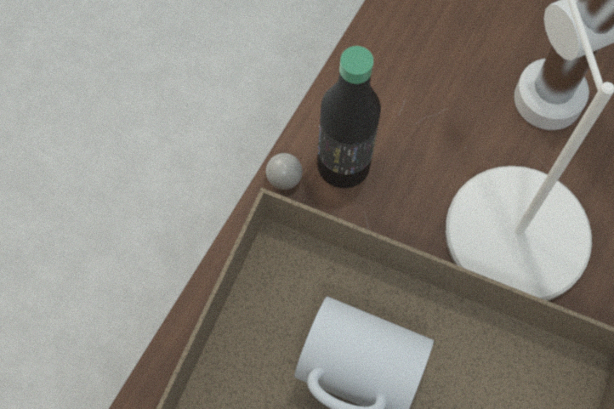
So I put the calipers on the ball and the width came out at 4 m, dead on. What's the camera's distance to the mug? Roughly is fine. approx. 93 centimeters
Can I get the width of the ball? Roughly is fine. I think there's been a mix-up: it looks like 4 centimeters, not 4 m.
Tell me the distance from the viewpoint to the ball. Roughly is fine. approx. 106 centimeters
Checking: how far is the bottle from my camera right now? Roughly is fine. approx. 96 centimeters
